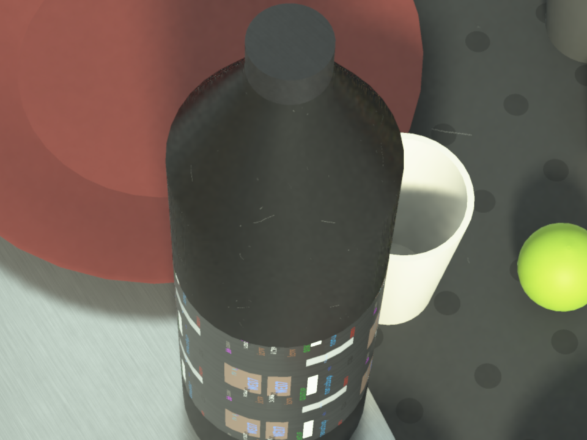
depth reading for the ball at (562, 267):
88 centimetres
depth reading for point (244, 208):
65 centimetres
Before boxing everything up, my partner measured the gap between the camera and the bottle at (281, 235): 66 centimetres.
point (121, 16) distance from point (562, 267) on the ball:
27 centimetres
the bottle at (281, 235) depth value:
66 centimetres
